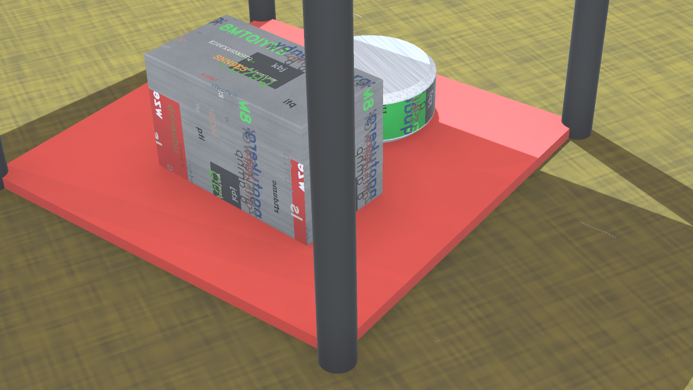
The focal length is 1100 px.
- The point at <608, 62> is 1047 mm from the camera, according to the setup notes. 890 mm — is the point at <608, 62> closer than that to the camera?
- no
